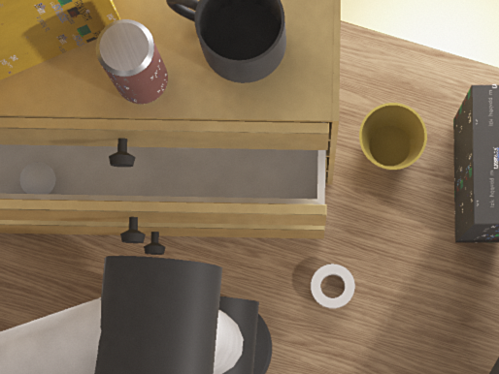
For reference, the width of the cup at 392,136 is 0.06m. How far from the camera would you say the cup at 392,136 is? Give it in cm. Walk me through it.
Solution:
True size = 6.0 cm (your figure)
Edge pixels: (359, 136), (426, 136)
Apparent size = 426 − 359 = 67 px
Focal length ≈ 1400 px
Depth = focal length × true size ÷ apparent size = 1400 × 6.0 ÷ 67 = 125.4 cm
